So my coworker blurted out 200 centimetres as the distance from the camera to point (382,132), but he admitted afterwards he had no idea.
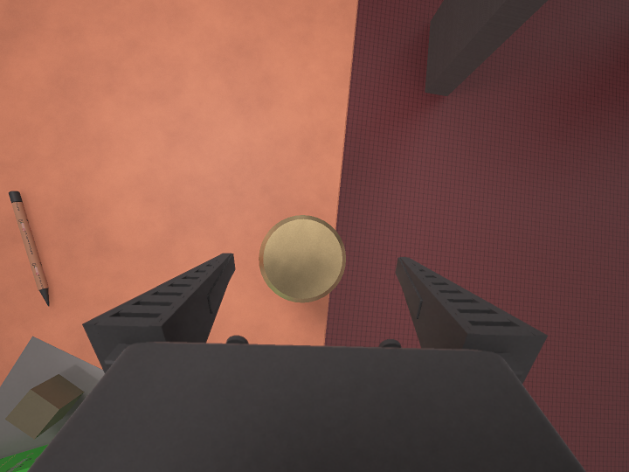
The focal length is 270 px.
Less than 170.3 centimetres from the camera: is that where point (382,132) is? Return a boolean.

true

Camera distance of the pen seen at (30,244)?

29.6 centimetres

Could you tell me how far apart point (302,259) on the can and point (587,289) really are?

142.4 centimetres

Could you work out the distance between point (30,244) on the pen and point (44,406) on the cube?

16.6 centimetres

